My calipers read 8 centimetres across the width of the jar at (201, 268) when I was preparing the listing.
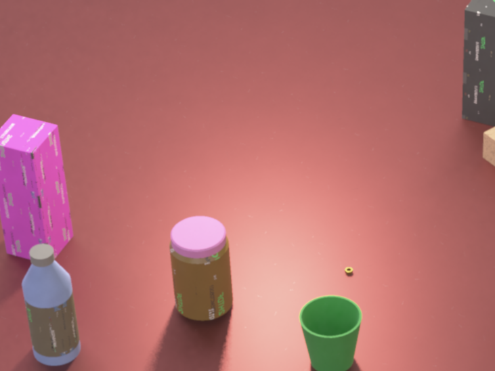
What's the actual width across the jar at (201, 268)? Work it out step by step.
Real size ≈ 8.0 cm (from the question)
No estimate is needed, so the answer is 8.0 cm.
